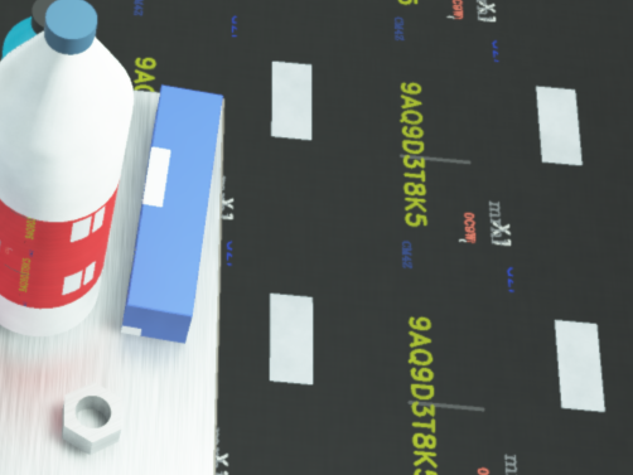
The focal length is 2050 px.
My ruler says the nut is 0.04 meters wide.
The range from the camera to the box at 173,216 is 1.45 meters.
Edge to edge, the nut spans 0.04 meters.
